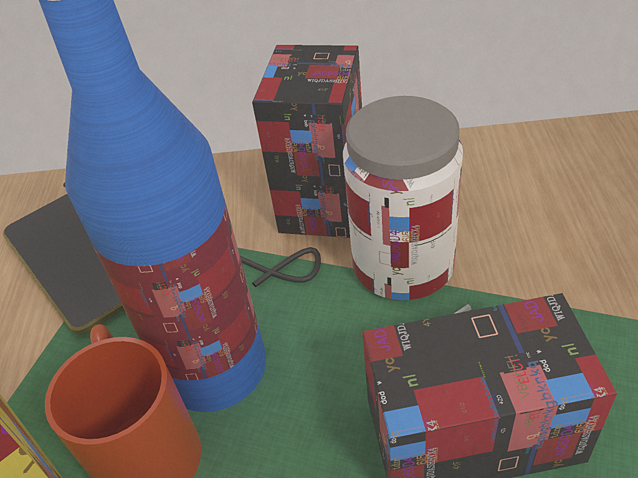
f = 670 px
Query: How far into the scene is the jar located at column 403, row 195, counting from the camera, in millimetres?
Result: 421 mm
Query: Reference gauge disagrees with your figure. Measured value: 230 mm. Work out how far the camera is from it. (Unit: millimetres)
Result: 230 mm
